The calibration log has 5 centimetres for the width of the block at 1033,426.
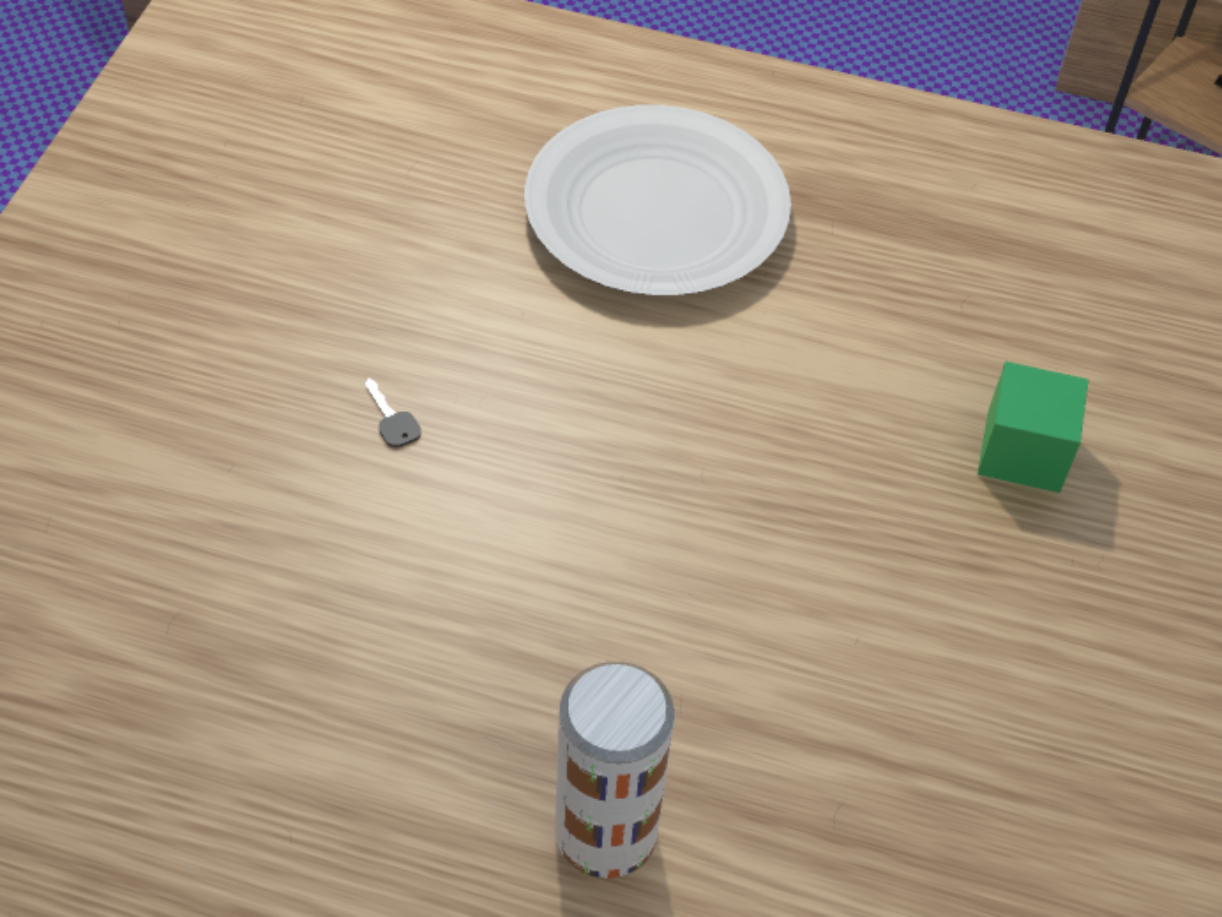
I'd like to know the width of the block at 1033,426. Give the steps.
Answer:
Actual size = 5.0 cm (your figure)
So the width is 5.0 cm.
